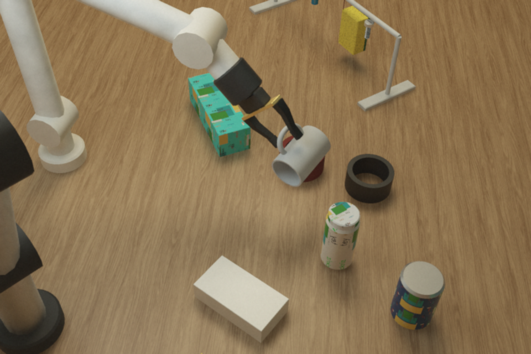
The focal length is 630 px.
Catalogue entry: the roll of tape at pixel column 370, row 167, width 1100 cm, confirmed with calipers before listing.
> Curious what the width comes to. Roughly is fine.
That 1100 cm doesn't fit this picture. I'd estimate 9 cm.
